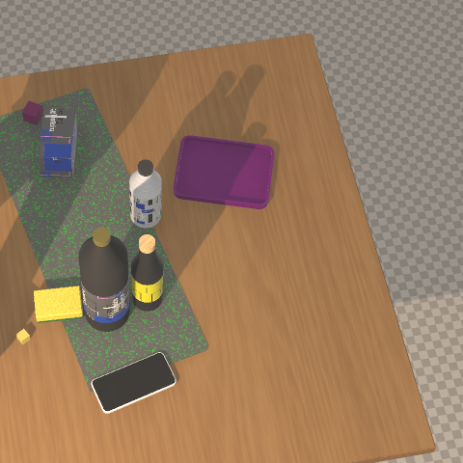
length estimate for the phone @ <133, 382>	0.15 meters
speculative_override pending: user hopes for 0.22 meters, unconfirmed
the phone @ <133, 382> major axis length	0.15 meters
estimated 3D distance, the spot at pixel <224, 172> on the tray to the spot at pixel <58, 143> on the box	0.35 meters
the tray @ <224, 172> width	0.2 meters
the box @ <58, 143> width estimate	0.07 meters
